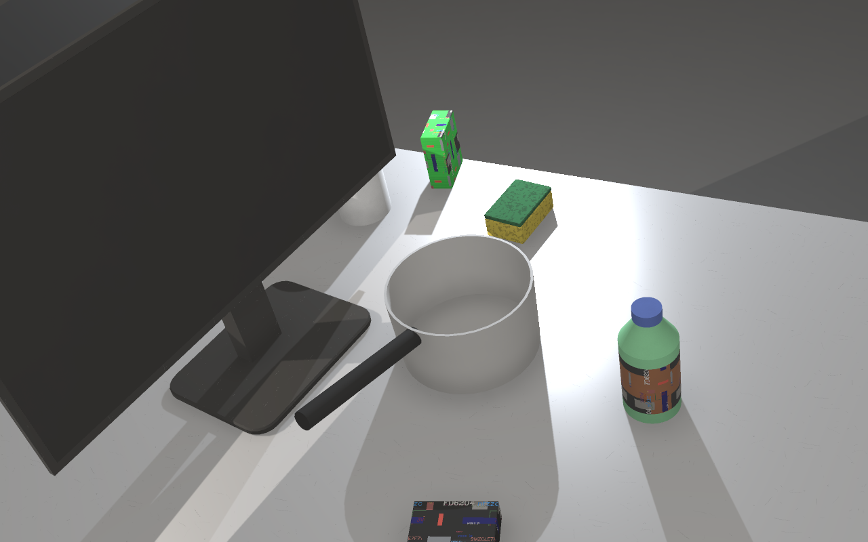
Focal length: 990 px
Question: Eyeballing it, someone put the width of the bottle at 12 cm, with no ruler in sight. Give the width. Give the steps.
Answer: Depth: about 98.7 cm
Edges: (619, 361), (679, 359)
Size in pixels = sqrt((679 - 619)^2 + (361 - 359)^2) = 60 px
Physical size = depth * size in pixels / focal length = 98.7 * 60 / 990 = 6.0 cm
